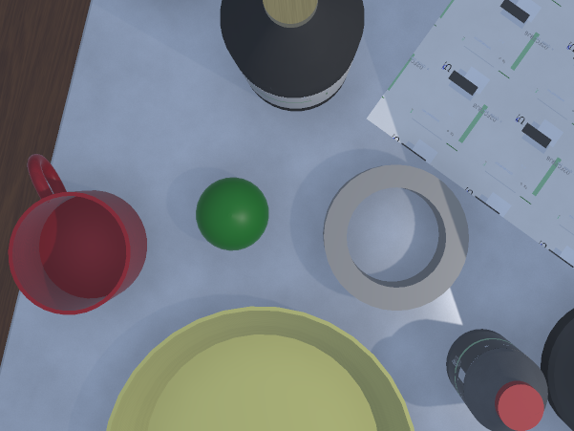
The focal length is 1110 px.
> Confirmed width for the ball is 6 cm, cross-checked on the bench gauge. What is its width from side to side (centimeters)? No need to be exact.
6 cm
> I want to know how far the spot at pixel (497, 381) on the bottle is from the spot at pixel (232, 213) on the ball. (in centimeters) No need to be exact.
25 cm
